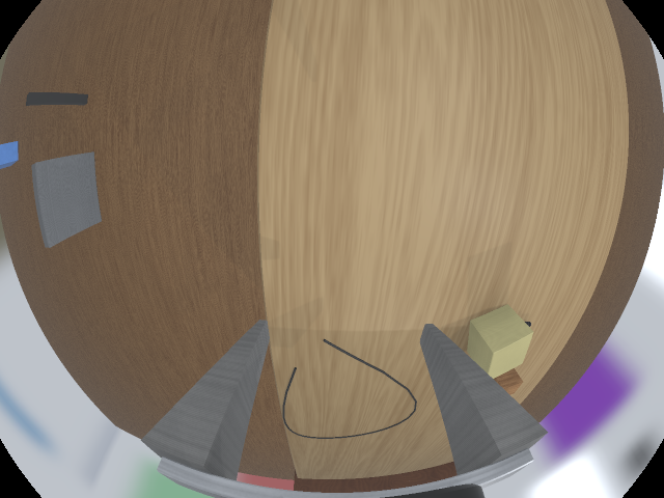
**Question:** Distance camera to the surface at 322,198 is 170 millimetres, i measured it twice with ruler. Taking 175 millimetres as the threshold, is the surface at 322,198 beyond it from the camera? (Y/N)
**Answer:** N

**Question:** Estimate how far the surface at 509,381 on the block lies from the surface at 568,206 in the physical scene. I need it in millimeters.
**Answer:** 246 millimetres

